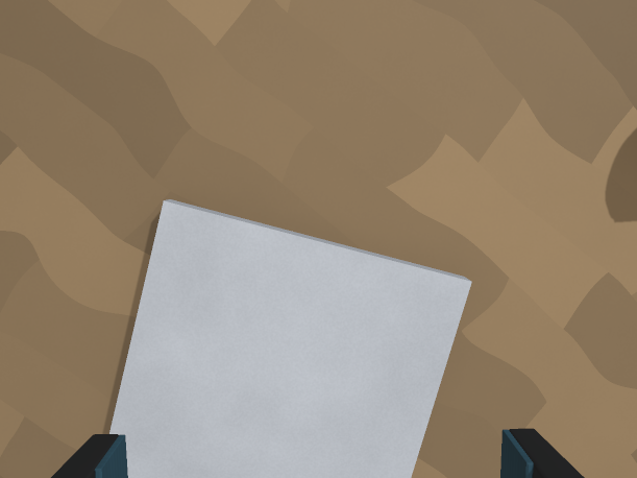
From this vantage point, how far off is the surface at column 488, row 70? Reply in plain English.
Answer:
Roughly 16.6 centimeters.
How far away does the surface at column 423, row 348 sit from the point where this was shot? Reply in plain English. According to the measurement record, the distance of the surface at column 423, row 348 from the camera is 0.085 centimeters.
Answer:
That 0.085 centimeters doesn't fit this picture. I'd estimate 17 centimeters.
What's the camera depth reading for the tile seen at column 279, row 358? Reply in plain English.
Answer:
I'd say 16.8 centimeters.
